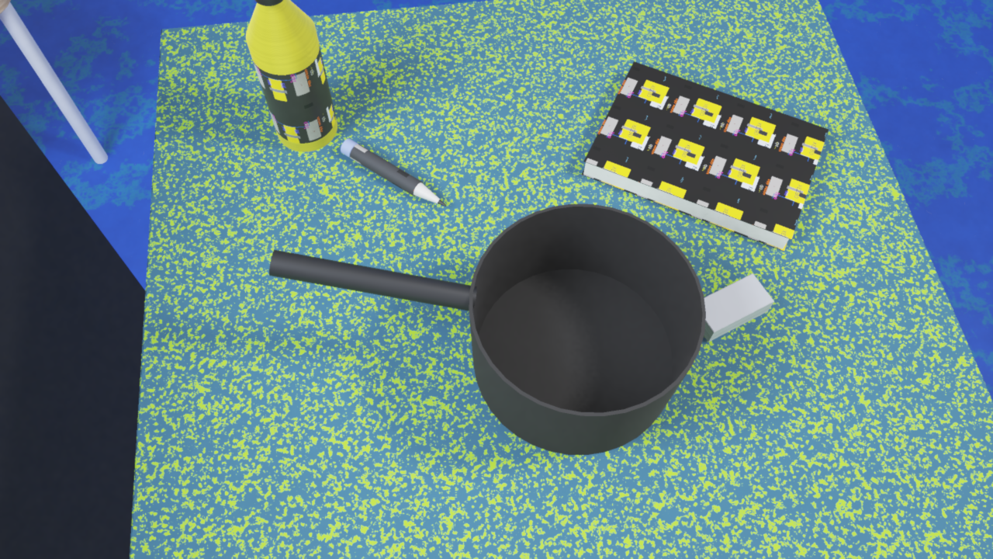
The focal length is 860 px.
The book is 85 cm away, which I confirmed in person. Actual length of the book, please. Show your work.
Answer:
Depth ≈ 85.0 cm (given)
Edges: (604, 119), (808, 190)
Size in the image = √((808 − 604)² + (190 − 119)²) = 216 px
Real size = depth × size in the image / focal length = 85.0 × 216 / 860 = 21.3 cm
